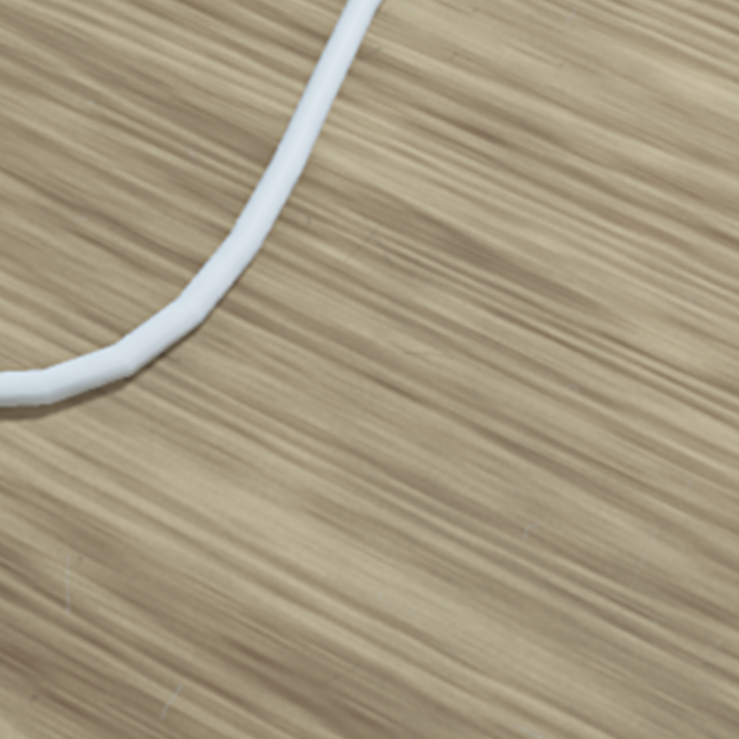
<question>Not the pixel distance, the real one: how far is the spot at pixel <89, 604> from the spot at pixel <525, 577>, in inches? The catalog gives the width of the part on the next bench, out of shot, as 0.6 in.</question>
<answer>Around 2.6 in.</answer>
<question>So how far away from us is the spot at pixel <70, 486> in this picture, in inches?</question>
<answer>Around 6.6 in.</answer>
